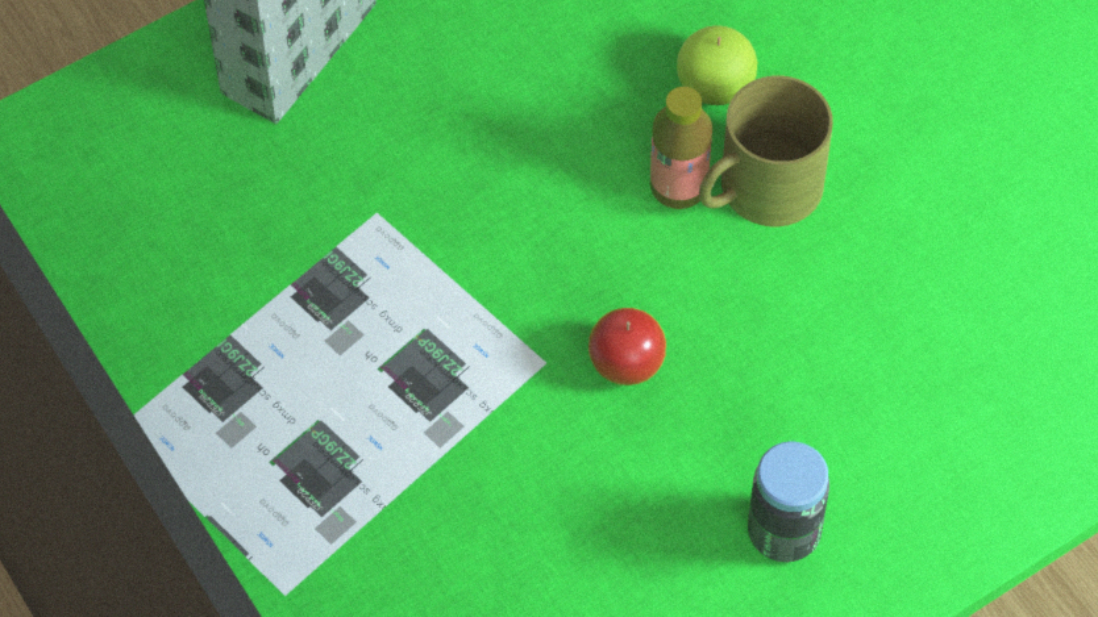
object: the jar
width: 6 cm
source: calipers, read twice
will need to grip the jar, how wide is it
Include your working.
Real span = 6.0 cm (given)
There's nothing to calculate: the width is 6.0 cm.
